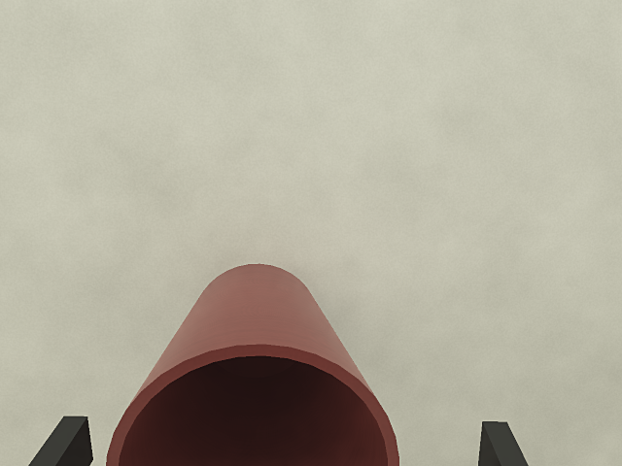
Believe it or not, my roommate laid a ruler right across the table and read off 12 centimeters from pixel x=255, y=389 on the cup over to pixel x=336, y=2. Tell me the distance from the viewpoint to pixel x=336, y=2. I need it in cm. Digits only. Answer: 16.7
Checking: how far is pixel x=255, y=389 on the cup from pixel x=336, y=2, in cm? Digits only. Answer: 12
